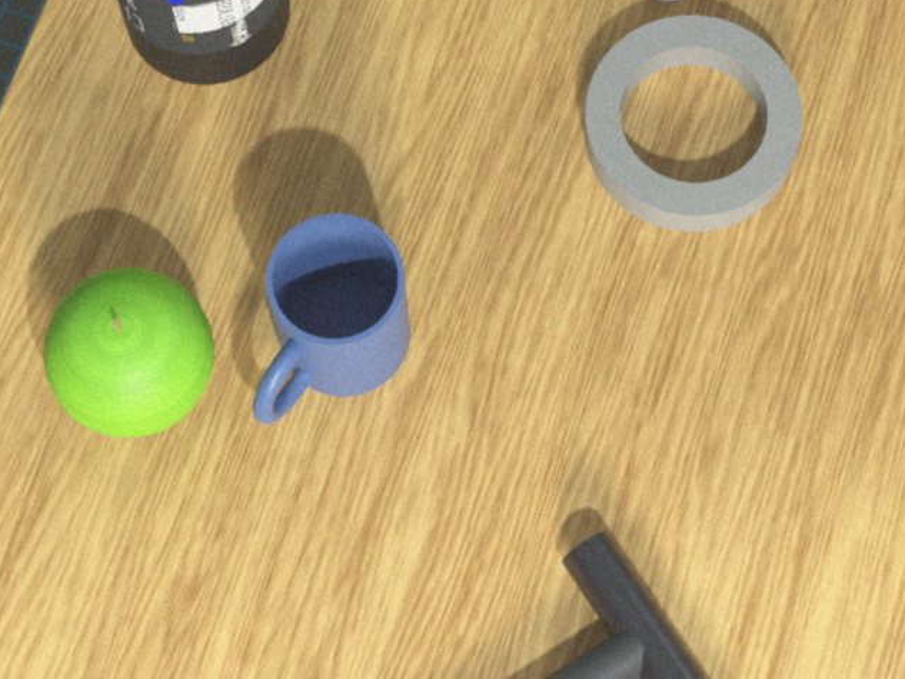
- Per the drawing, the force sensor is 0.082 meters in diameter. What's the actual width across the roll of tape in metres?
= 0.11
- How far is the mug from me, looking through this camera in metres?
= 1.33
